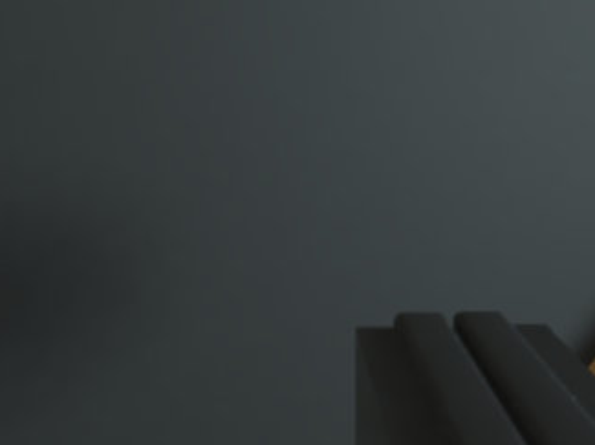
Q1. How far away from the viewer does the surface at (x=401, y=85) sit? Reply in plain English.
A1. I'd estimate 7 inches.

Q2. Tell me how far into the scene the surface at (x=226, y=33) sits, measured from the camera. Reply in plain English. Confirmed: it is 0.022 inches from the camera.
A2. Roughly 6.7 inches. The 0.022 inches figure must have the wrong number or unit.

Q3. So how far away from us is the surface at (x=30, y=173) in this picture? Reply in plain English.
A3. Close to 7.1 inches.

